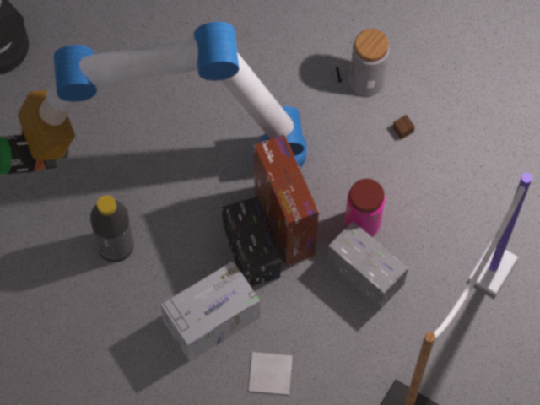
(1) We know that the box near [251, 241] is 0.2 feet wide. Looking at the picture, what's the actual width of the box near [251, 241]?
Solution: 0.2 feet
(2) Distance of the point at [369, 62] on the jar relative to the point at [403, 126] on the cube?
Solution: about 0.4 feet
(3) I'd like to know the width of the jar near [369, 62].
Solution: about 0.2 feet
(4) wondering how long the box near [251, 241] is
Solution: about 0.4 feet
